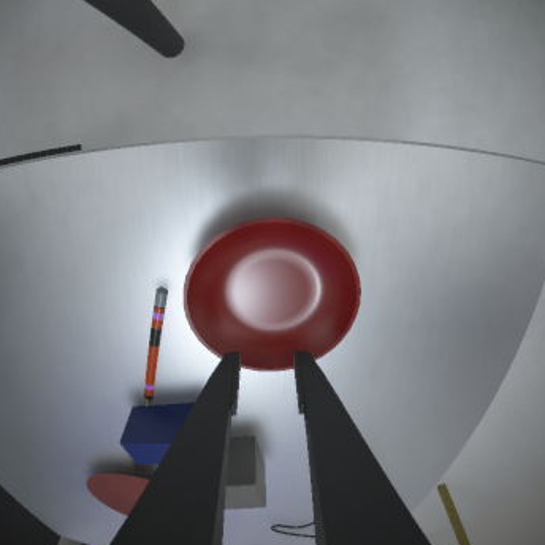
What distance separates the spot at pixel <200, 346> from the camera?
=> 248 mm.
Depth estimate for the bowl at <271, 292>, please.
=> Roughly 225 mm from the viewpoint.
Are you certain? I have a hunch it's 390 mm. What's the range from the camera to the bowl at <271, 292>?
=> It's 225 mm away.
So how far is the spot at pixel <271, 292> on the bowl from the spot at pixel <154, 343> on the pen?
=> Around 101 mm.
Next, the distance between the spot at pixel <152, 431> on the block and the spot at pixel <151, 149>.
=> Somewhere around 234 mm.
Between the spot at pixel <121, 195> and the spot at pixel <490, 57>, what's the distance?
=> Roughly 1393 mm.
